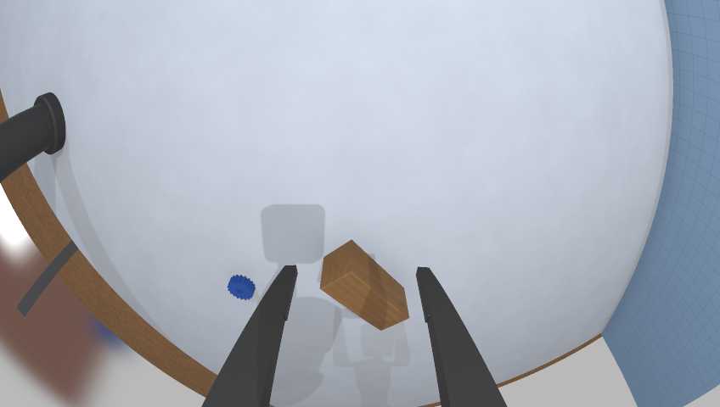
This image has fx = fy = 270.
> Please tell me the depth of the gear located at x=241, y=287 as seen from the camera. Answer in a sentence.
I'd say 30.4 cm.
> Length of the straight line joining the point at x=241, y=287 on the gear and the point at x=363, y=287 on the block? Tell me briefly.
Looks like 16.5 cm.
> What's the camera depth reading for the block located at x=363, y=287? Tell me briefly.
24.9 cm, roughly.
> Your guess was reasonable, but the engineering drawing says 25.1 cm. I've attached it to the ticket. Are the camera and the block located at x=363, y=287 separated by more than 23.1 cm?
yes
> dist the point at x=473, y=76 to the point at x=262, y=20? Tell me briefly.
Straight line: 18.3 cm.
